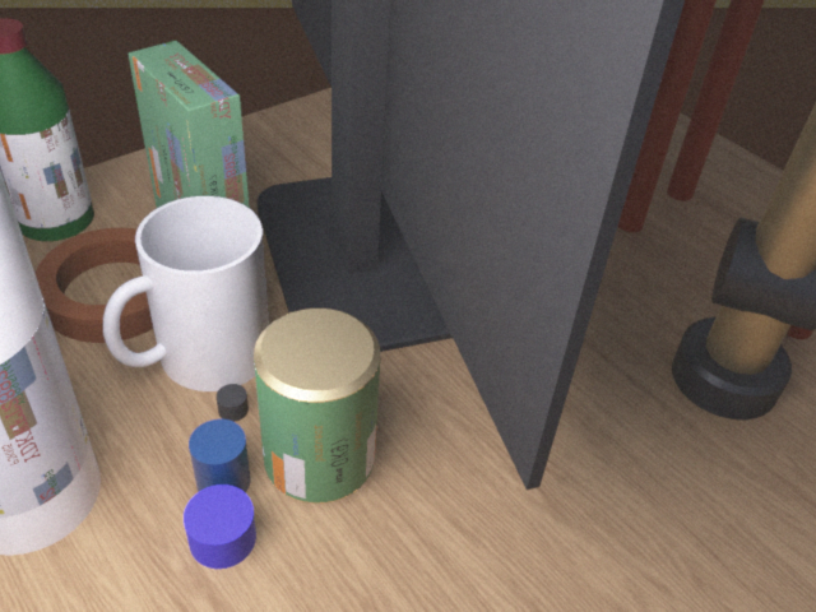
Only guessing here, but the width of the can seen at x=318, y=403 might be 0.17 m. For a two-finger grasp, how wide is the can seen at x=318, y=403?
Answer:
0.069 m
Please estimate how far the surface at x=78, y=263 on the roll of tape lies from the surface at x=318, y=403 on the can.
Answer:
0.311 m
